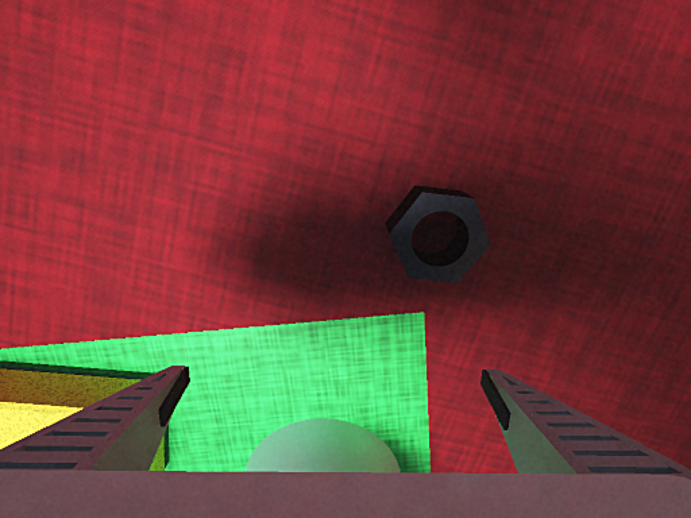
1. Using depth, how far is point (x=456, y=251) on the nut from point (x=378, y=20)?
10.4 centimeters
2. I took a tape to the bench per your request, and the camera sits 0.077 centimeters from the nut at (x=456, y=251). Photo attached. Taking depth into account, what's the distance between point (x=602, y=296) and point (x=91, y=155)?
25.2 centimeters
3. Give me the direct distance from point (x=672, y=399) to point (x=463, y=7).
23 centimeters
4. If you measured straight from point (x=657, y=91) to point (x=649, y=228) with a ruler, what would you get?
6.2 centimeters
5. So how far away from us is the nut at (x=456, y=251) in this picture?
0.077 centimeters can't be right. It looks like about 20.1 centimeters.
